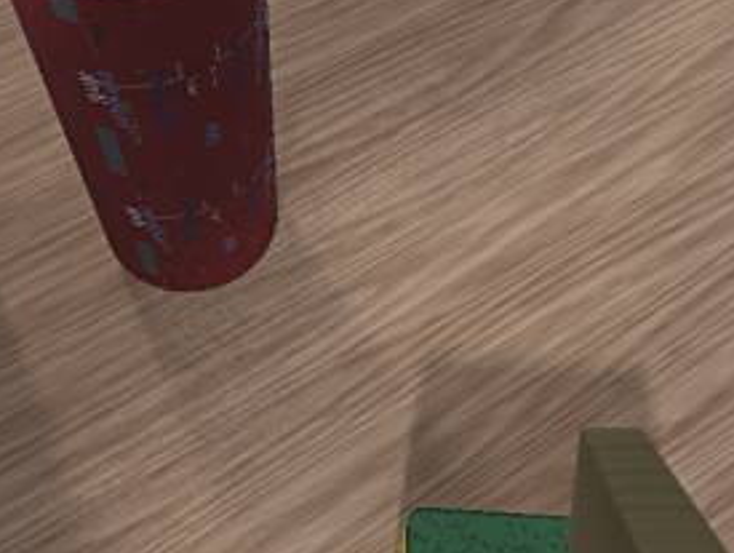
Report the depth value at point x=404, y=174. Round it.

29 cm

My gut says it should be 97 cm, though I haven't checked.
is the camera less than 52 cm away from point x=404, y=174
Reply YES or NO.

YES

